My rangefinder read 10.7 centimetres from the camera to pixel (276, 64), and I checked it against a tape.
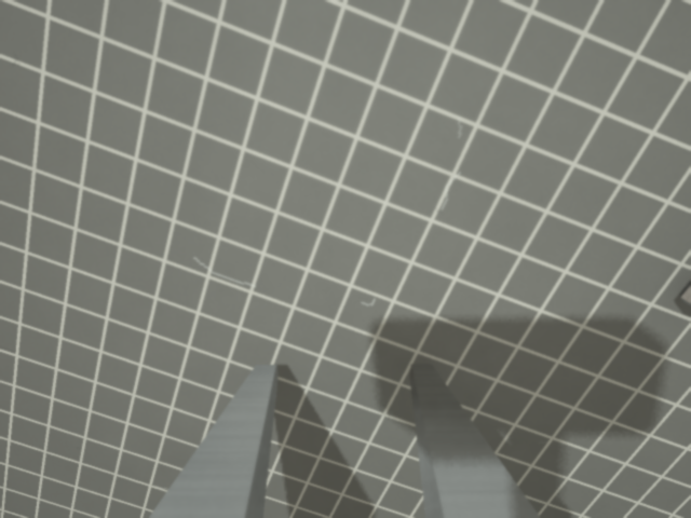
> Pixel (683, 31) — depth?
about 9.9 centimetres
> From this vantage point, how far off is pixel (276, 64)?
10.7 centimetres
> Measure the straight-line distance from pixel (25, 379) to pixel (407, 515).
about 13.2 centimetres
